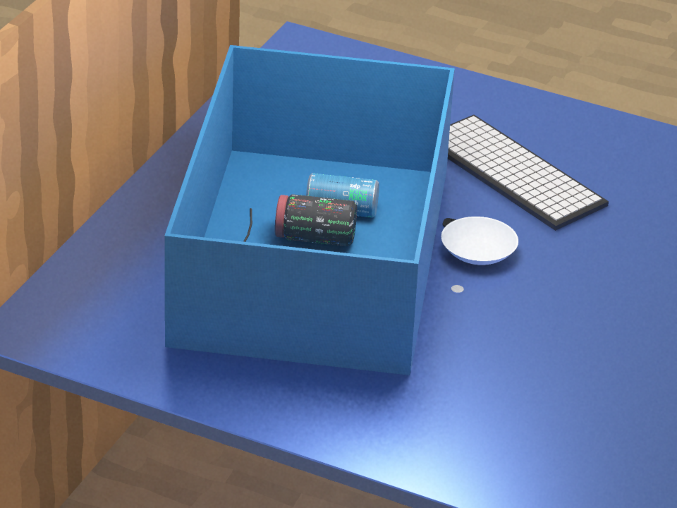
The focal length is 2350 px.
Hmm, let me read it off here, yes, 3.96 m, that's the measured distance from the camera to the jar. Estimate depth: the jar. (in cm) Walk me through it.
Depth = 396.0 cm (given)
No estimate is needed, so the answer is 396.0 cm.
